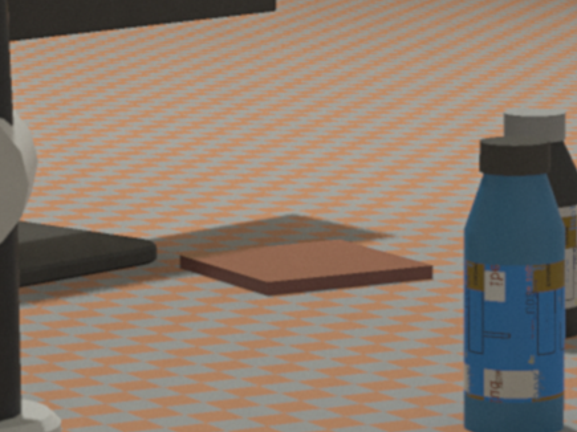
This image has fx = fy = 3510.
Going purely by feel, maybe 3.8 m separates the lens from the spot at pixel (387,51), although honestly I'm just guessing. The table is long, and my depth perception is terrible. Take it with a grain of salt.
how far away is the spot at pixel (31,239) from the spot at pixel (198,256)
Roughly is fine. 0.1 m
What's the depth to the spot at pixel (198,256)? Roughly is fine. 1.9 m
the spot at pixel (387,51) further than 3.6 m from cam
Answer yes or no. No
